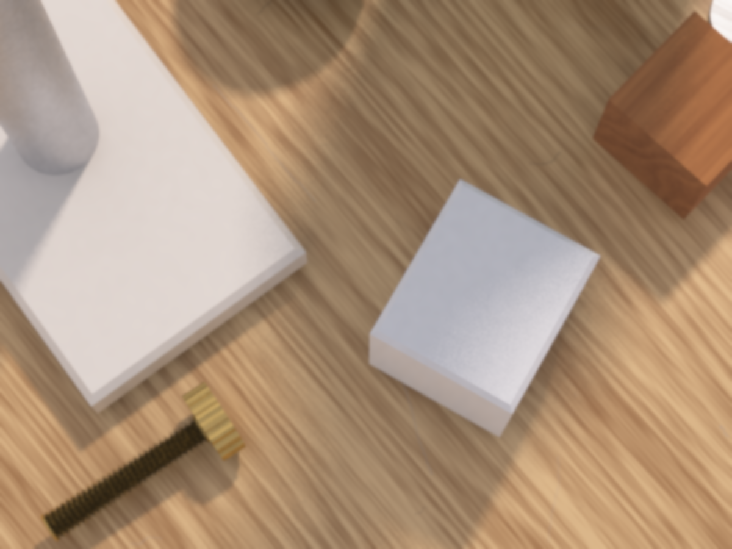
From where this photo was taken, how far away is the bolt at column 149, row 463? about 43.3 centimetres
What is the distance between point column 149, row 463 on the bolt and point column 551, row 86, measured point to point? about 14.4 centimetres
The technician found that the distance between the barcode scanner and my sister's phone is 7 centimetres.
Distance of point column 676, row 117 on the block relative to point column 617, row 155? about 3 centimetres
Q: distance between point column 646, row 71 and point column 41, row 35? about 15.1 centimetres
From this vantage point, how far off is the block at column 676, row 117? about 43.3 centimetres
